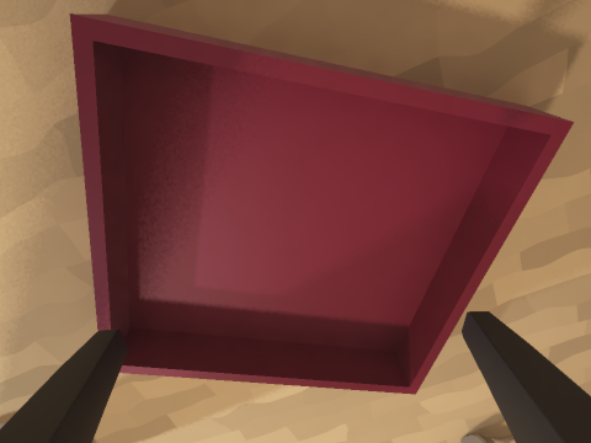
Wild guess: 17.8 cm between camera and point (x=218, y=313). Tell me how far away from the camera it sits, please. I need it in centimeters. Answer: ~20.3 cm
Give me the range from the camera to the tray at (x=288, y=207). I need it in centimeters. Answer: ~17.2 cm
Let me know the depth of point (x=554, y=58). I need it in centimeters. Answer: ~15 cm
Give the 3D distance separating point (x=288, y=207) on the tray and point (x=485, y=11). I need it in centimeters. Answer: ~11.2 cm
